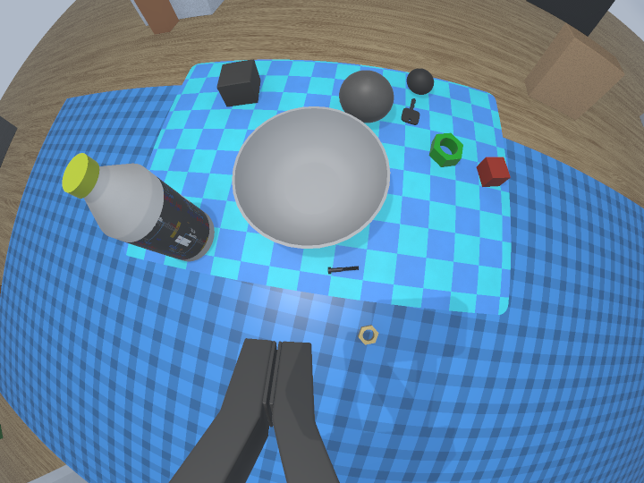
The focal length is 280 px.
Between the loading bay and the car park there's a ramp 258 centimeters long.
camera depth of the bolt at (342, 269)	30 centimeters.
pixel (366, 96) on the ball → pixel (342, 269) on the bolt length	20 centimeters.
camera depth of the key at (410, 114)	35 centimeters.
